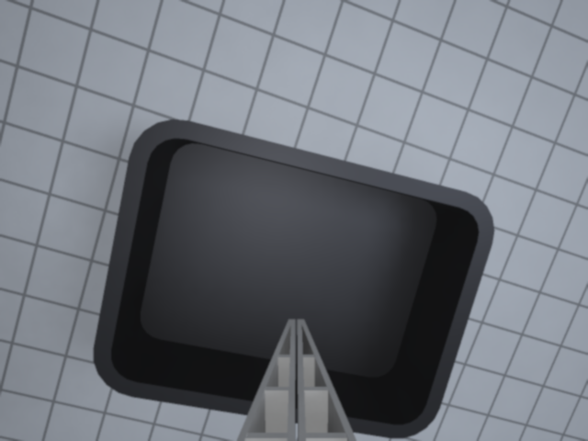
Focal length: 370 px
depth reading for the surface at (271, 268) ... 21.5 centimeters
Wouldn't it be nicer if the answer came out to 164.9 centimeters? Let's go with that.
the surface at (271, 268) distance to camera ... 21.5 centimeters
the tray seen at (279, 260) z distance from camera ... 21.5 centimeters
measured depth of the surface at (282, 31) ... 19.9 centimeters
